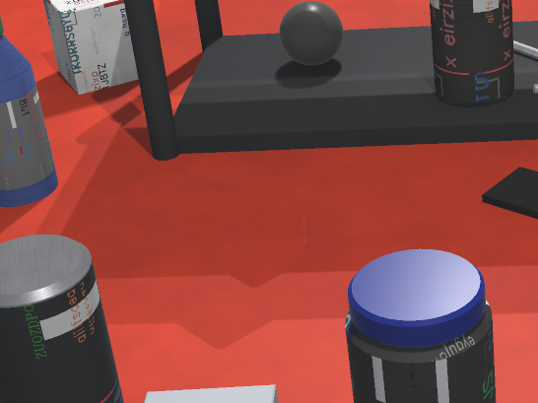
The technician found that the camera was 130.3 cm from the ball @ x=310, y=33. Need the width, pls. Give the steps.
Distance ~ 130.3 cm (given)
Edge pixels: (279, 33), (342, 33)
Size in the image = 342 - 279 = 63 px
Focal length ~ 1260 px
Physical size = distance * size in the image / focal length = 130.3 * 63 / 1260 = 6.5 cm
